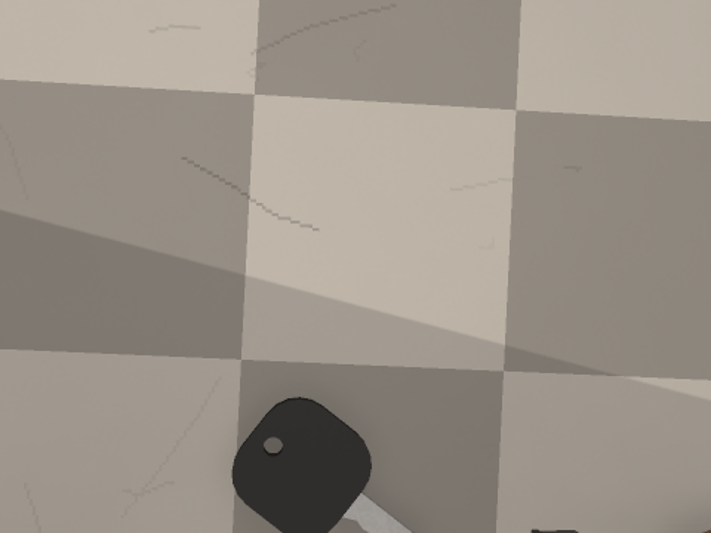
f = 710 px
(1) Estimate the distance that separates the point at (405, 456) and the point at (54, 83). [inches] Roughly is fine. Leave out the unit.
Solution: 4
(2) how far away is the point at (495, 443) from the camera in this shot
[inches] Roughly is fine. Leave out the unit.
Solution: 6
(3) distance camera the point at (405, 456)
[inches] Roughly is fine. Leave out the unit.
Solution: 6
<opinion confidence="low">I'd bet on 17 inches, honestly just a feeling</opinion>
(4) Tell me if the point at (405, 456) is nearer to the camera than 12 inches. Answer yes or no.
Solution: Yes
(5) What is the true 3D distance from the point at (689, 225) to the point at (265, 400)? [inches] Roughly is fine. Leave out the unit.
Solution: 4
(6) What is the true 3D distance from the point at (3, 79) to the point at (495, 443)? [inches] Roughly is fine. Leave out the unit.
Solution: 5
